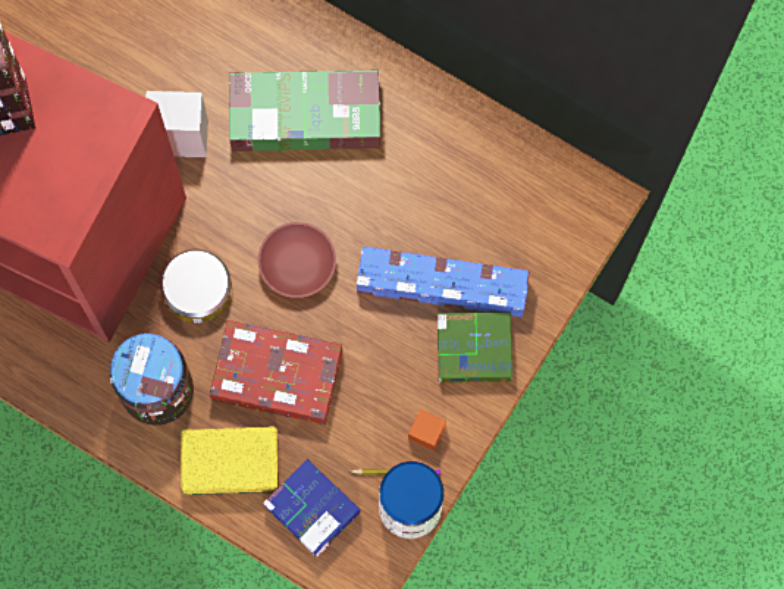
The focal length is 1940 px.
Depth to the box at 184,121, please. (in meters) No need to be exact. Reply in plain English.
Roughly 2.3 m.
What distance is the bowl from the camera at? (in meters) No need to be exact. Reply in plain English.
I'd say 2.4 m.
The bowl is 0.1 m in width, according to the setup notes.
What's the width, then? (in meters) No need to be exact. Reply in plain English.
0.1 m wide.
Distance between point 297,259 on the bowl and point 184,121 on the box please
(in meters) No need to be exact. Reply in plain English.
It comes to 0.2 m.
